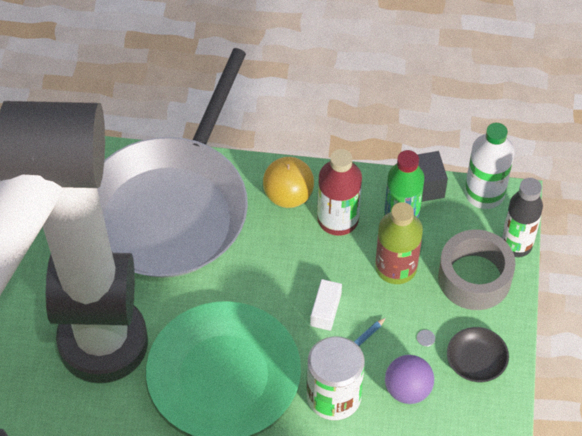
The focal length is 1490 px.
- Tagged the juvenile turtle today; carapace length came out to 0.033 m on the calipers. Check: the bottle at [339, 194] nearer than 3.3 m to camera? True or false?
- true
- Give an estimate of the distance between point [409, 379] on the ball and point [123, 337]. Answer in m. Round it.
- around 0.4 m
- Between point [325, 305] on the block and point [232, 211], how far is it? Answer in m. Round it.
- around 0.2 m
